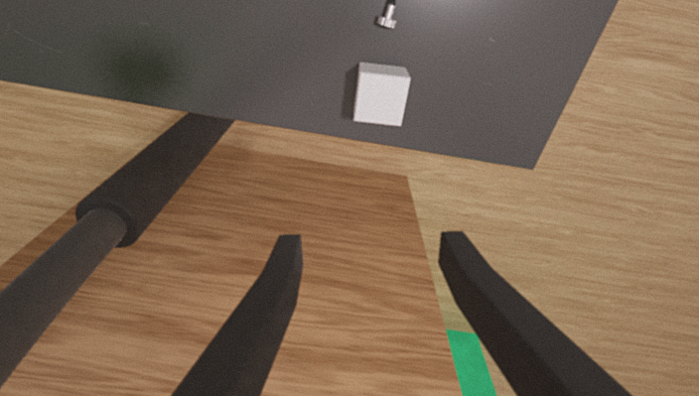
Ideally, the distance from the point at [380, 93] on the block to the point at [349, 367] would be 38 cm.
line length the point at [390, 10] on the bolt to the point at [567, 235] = 125.5 cm
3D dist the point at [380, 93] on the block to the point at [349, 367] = 43.6 cm
